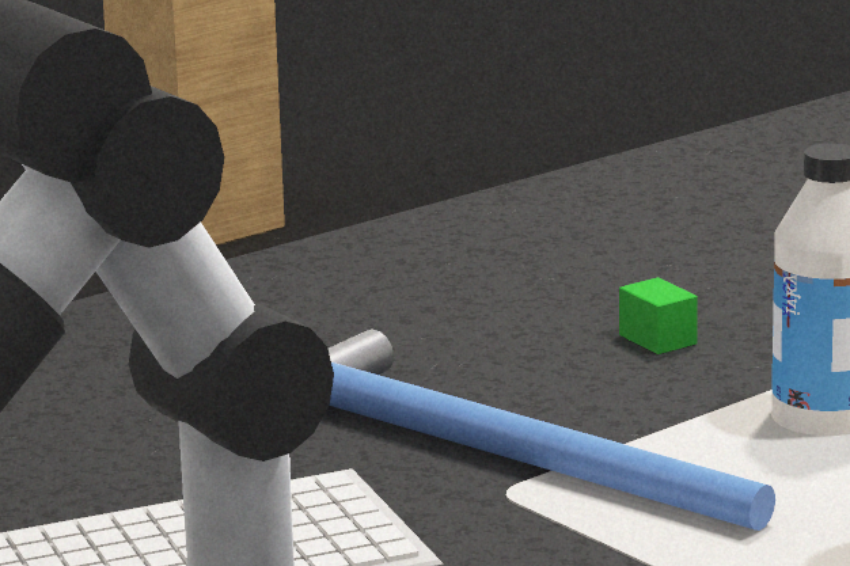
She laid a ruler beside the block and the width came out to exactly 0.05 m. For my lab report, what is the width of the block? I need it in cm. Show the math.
Physical size = 5.0 cm (as stated)
There's nothing to calculate: the width is 5.0 cm.
